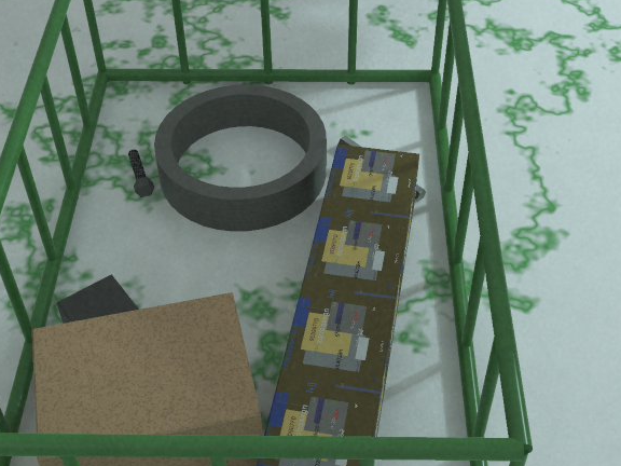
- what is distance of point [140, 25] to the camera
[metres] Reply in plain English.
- Depth: 0.636 meters.
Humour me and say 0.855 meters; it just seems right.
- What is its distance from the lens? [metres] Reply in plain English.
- Depth: 0.636 meters.
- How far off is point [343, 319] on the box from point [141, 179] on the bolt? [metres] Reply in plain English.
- They're about 0.161 meters apart.
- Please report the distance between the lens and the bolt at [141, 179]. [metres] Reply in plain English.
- About 0.522 meters.
